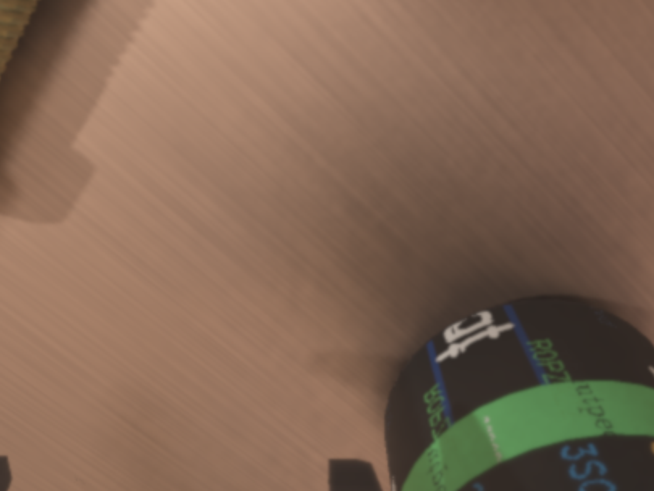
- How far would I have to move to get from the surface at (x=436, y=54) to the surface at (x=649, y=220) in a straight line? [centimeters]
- 5.8 centimetres
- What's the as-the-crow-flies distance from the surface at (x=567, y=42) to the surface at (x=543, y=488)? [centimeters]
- 7.9 centimetres
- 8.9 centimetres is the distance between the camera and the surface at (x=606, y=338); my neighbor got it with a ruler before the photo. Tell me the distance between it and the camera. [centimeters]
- 8.9 centimetres
